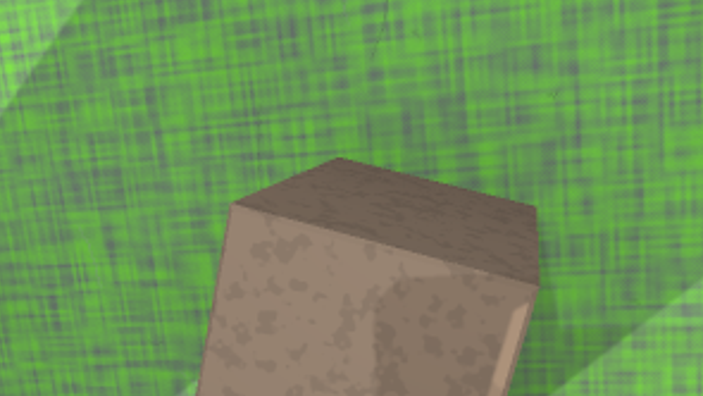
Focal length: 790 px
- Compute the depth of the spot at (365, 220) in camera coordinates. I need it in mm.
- 124 mm
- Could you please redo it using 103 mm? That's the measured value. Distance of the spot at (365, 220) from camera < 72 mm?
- no
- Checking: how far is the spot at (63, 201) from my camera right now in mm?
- 167 mm
